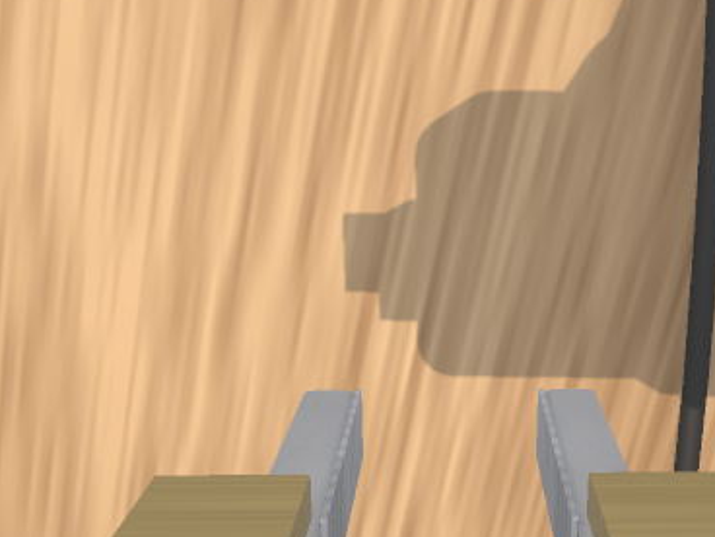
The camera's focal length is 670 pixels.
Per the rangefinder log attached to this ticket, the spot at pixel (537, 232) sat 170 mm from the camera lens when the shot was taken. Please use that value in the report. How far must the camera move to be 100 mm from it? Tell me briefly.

Going by the figure you gave, it's 70 mm.

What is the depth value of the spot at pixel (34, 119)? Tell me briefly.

Depth: 183 mm.

